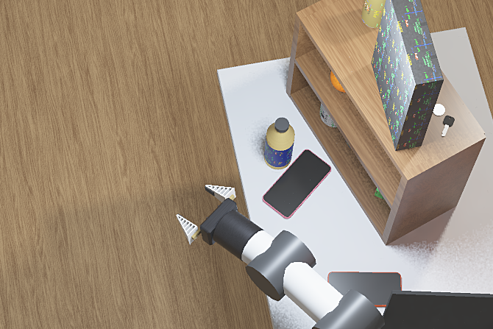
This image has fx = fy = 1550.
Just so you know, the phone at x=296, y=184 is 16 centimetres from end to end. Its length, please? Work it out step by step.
Physical size = 16.0 cm (as stated)
There's nothing to calculate: the length is 16.0 cm.
